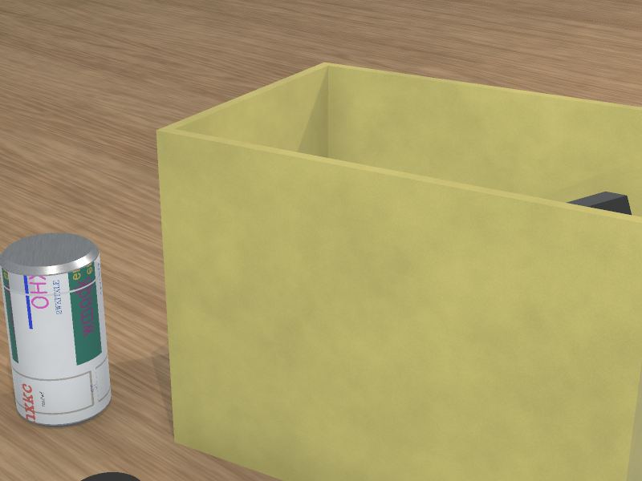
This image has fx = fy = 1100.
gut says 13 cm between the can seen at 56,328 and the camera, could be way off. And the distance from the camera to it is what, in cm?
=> 72.7
